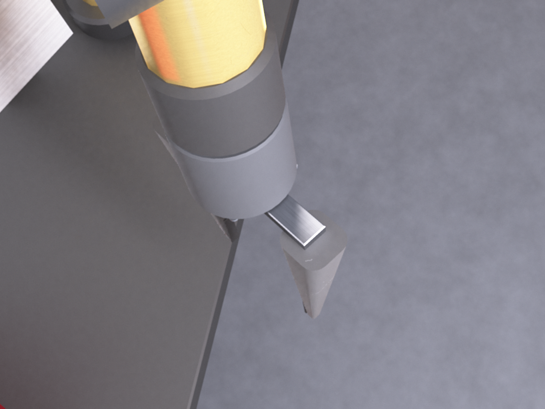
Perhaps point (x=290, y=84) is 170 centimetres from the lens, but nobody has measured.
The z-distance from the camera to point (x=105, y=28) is 66.1 centimetres.
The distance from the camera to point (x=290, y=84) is 136.1 centimetres.
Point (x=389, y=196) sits 127.1 centimetres from the camera.
